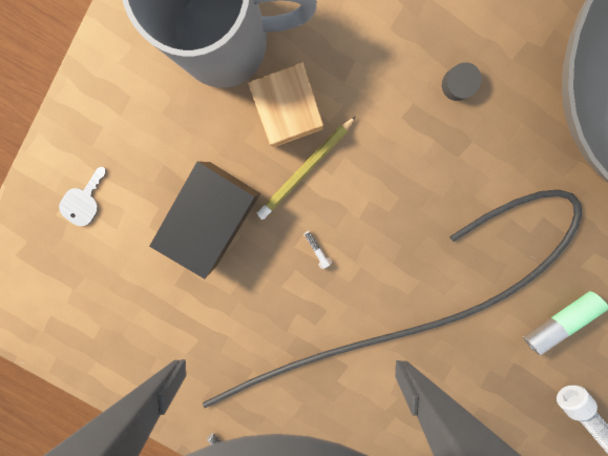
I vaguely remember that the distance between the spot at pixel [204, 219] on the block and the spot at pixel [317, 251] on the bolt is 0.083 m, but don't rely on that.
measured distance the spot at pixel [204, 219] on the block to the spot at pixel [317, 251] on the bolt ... 0.092 m.
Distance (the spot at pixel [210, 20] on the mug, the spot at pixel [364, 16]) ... 0.114 m.
